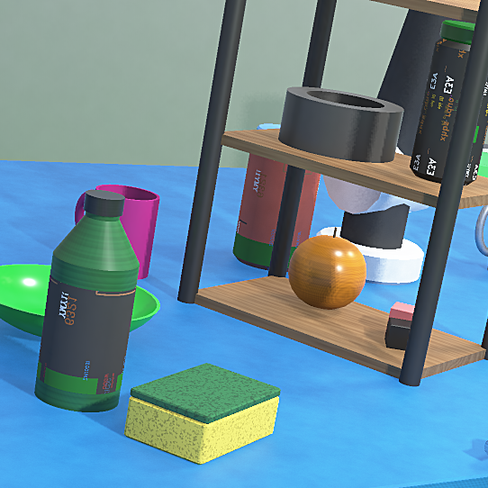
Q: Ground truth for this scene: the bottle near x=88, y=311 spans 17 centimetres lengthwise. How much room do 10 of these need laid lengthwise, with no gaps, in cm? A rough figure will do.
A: 170
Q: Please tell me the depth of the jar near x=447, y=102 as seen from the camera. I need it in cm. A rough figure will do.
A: 140
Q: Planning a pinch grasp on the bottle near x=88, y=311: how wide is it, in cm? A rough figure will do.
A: 7
